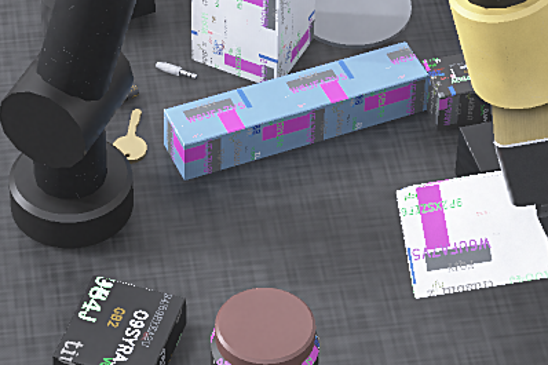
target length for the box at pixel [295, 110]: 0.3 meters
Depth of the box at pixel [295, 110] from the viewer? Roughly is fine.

1.8 meters

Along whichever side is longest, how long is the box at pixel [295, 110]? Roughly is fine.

0.2 meters

